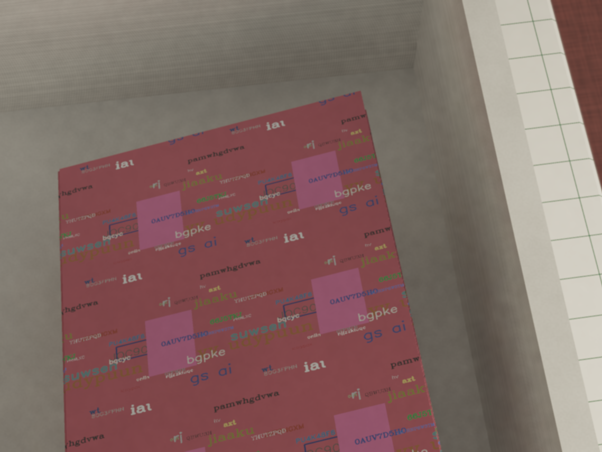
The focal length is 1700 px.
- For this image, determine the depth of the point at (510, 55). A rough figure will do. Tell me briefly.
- Around 74 cm.
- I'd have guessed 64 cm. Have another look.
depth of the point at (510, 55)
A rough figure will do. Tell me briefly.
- Roughly 74 cm from the viewpoint.
